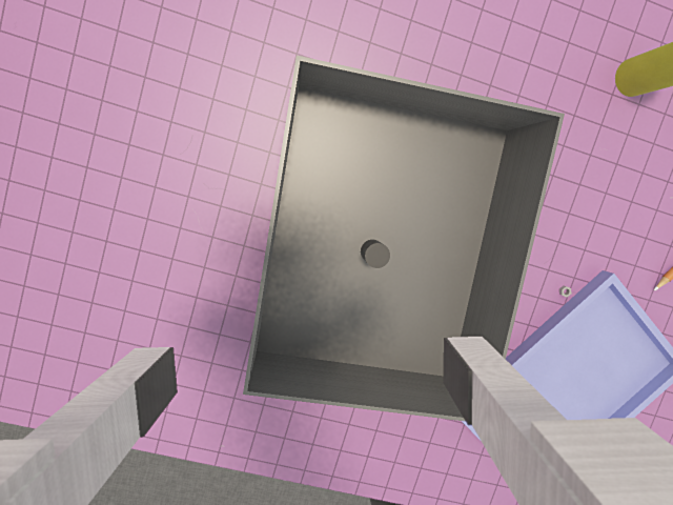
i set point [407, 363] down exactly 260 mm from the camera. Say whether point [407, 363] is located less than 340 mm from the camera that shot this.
Yes.
